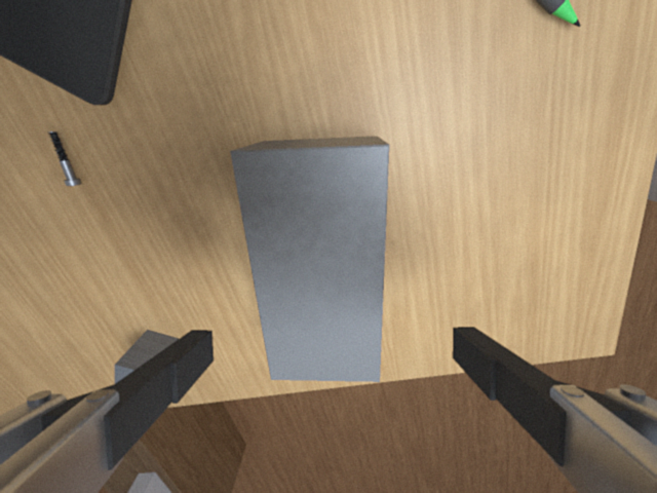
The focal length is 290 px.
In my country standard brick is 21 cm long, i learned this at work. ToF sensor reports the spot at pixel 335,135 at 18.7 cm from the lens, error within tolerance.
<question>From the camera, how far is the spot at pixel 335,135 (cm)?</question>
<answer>18.7</answer>
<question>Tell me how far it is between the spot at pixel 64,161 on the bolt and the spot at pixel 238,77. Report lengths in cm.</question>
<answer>13.7</answer>
